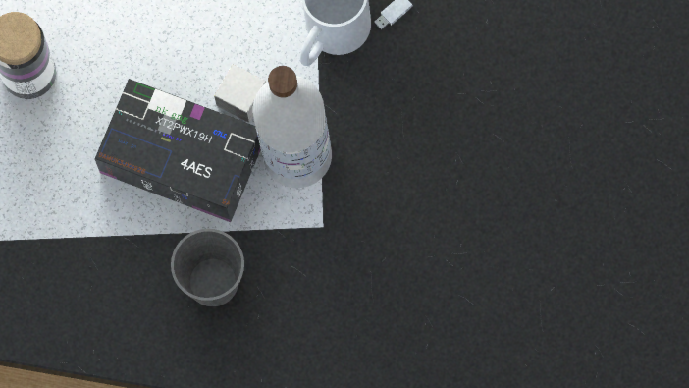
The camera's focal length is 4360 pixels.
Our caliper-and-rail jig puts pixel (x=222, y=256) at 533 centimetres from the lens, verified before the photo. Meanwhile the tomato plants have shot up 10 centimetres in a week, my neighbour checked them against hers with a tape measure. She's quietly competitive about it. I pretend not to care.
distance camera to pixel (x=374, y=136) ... 538 centimetres.
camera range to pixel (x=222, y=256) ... 533 centimetres.
